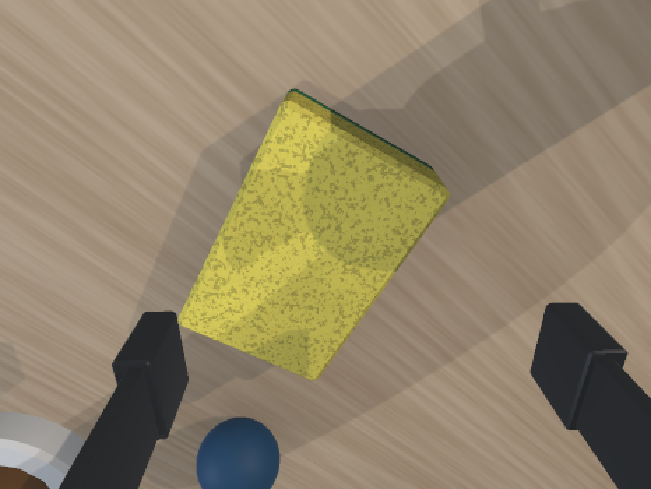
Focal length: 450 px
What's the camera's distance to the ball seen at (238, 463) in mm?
Maybe 207 mm.

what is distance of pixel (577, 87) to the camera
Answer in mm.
Roughly 166 mm.

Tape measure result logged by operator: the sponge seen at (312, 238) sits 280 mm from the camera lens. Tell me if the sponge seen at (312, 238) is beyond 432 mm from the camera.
no

